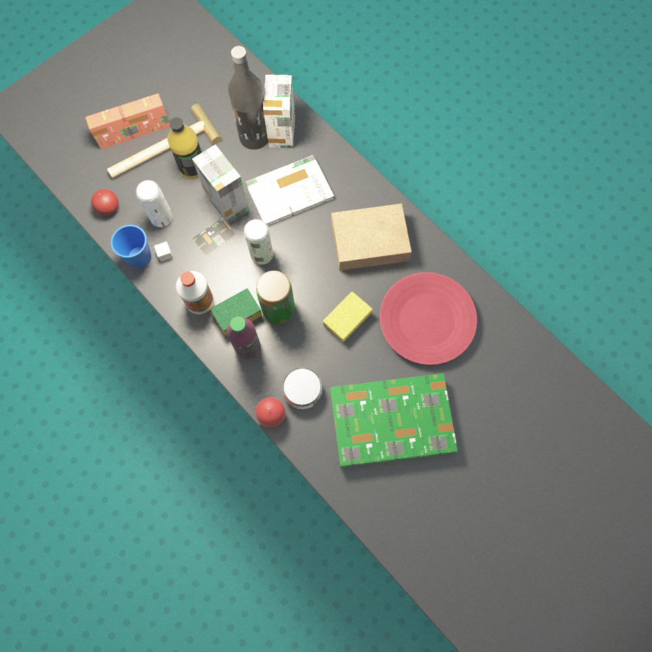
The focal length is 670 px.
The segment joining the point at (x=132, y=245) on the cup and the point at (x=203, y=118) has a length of 0.37 metres.
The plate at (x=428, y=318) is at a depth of 1.51 metres.
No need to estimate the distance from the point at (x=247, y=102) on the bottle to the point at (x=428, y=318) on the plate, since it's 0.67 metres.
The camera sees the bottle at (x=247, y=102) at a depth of 1.59 metres.
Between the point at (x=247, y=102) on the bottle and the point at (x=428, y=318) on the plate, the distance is 0.67 metres.
